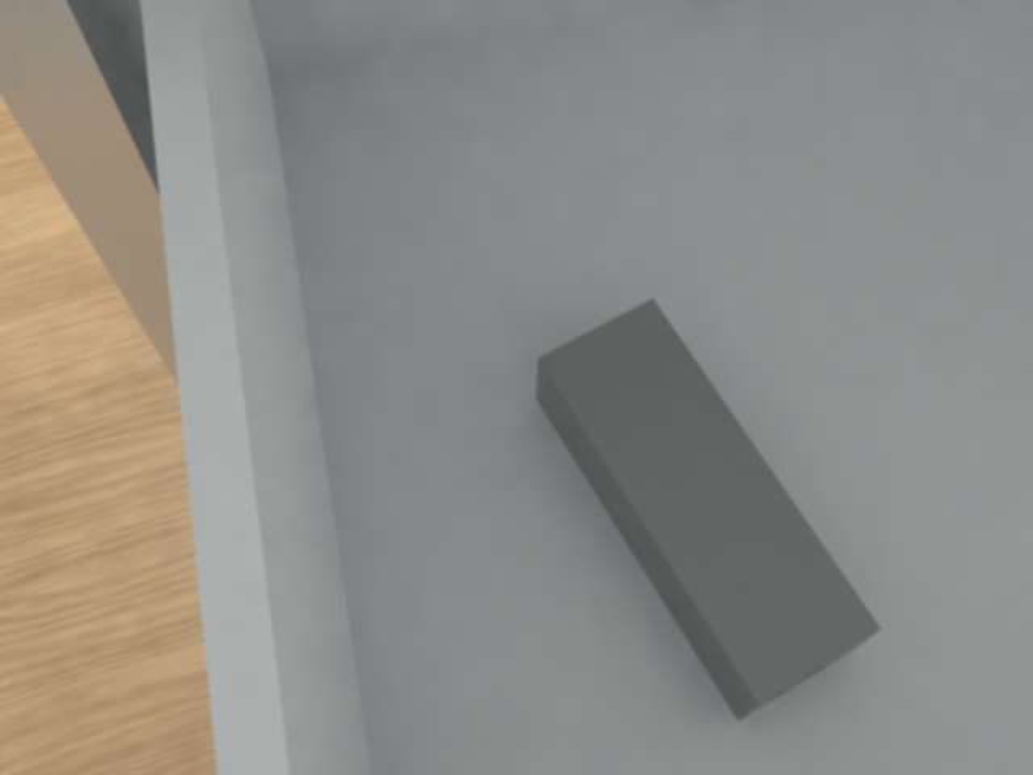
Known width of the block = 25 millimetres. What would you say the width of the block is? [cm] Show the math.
Actual size = 2.5 cm, as given
There's nothing to calculate: the width is 2.5 cm.
